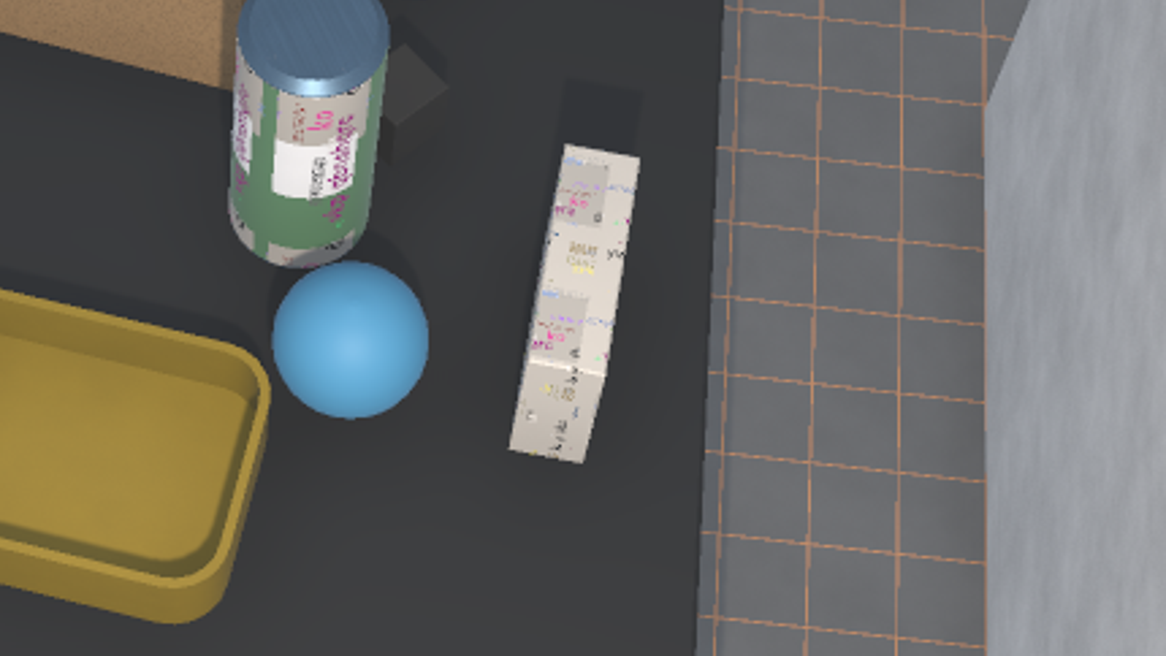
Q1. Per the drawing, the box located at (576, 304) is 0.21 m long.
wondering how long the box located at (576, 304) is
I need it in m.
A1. 0.21 m.

